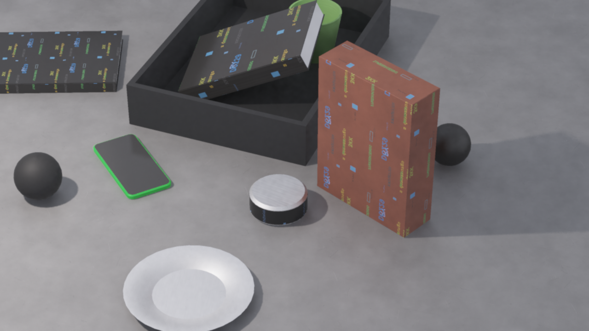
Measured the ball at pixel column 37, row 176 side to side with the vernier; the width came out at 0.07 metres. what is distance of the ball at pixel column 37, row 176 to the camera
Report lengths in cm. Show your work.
True span = 7.0 cm (your figure)
Endpoints: (20, 159), (54, 192)
Span in the image = √((54 - 20)² + (192 - 159)²) = 47 px
Focal length ≈ 1430 px
Distance = focal length × true span / span in the image = 1430 × 7.0 / 47 = 213.0 cm
